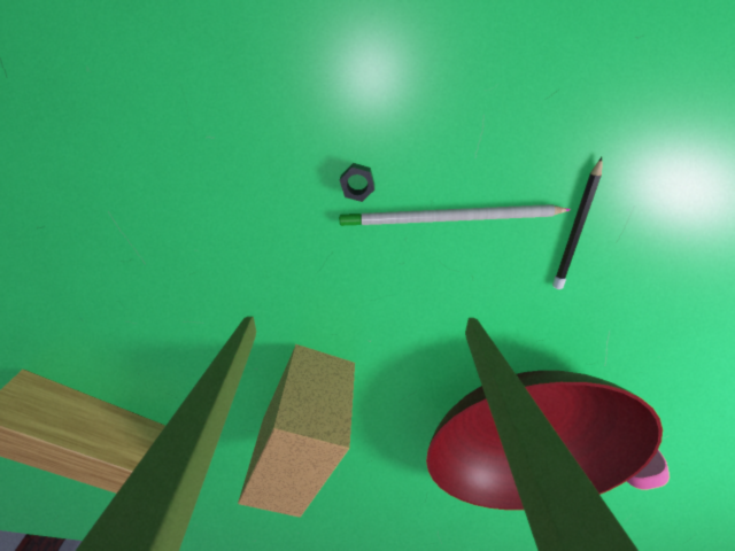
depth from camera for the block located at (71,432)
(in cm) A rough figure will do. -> Its depth is about 32 cm.
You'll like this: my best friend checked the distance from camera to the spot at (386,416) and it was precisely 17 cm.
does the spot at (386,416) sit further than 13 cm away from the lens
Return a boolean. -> True
